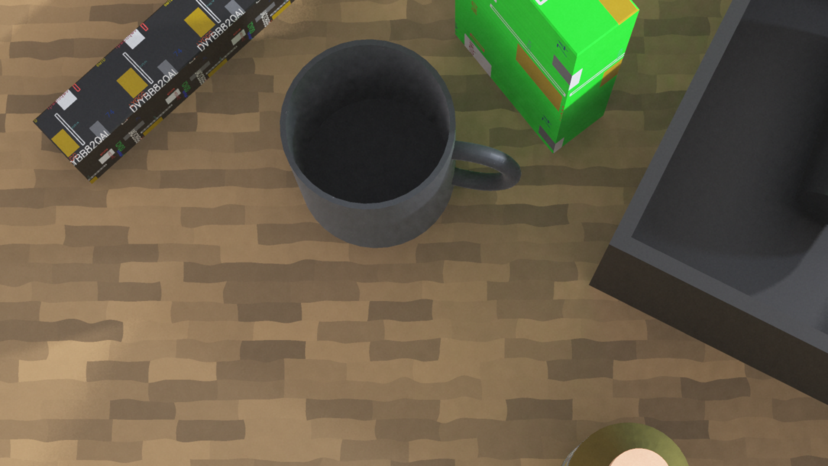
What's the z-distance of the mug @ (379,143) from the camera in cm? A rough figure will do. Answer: 91
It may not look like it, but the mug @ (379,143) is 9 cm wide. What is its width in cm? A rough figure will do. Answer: 9
